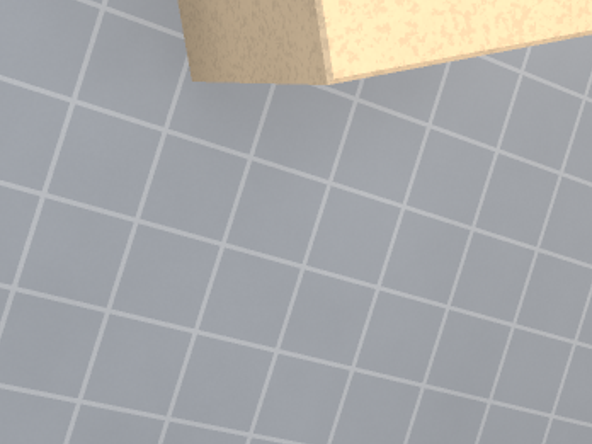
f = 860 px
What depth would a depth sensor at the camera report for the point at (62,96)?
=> 19 cm
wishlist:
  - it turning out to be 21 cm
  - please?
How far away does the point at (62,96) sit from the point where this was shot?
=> 19 cm
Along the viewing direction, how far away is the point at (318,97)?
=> 22 cm
